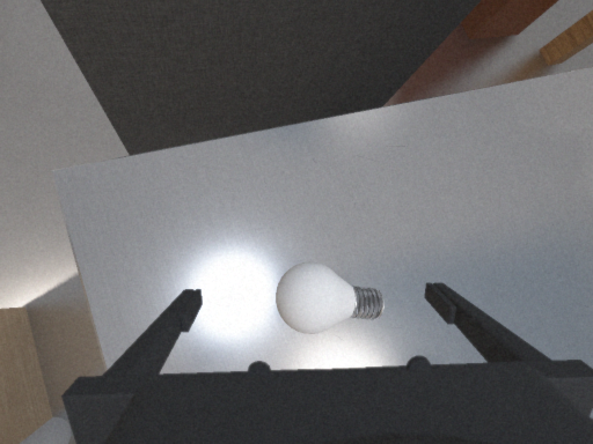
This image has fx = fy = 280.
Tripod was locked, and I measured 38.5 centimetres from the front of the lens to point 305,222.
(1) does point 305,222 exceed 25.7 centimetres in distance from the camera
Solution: Yes.
